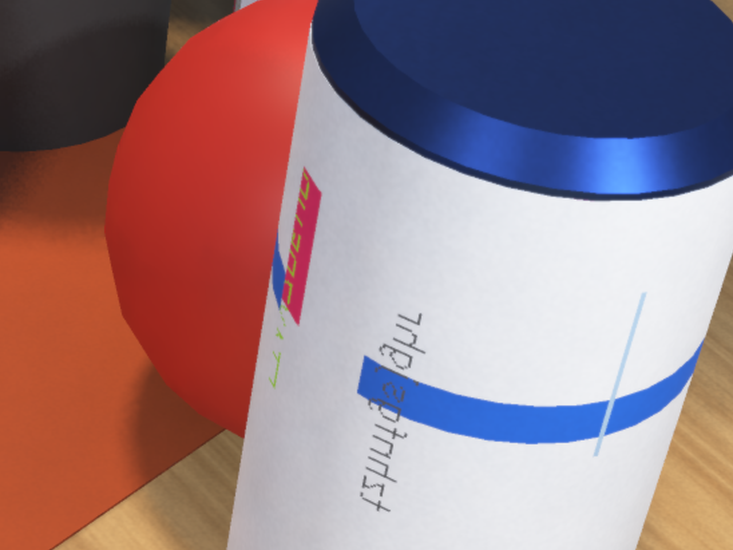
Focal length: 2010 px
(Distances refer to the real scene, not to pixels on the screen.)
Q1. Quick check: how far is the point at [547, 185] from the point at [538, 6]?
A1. roughly 3 centimeters

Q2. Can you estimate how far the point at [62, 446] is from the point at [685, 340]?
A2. roughly 15.4 centimeters

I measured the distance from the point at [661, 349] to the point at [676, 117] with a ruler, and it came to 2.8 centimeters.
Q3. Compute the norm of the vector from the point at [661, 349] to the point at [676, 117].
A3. 2.8 centimeters

